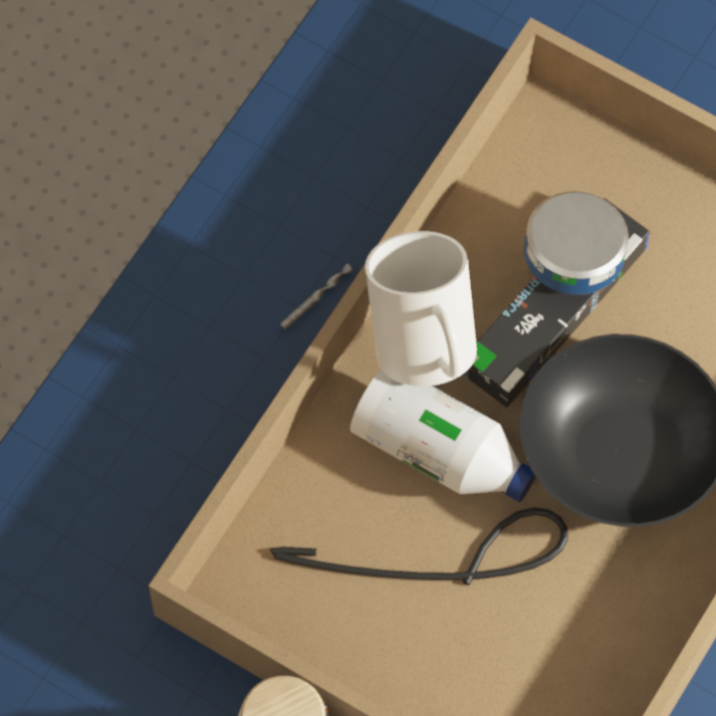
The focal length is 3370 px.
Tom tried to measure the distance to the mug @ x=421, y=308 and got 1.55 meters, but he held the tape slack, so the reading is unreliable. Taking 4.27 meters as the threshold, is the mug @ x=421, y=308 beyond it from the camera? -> no
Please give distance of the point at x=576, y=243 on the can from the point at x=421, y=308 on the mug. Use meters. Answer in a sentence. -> The point at x=576, y=243 on the can and the point at x=421, y=308 on the mug are 0.17 meters apart.
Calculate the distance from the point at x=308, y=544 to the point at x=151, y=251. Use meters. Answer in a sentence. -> The direct distance between the point at x=308, y=544 and the point at x=151, y=251 works out to 0.3 meters.
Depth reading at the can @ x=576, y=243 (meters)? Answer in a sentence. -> The depth of the can @ x=576, y=243 is 2.79 meters.
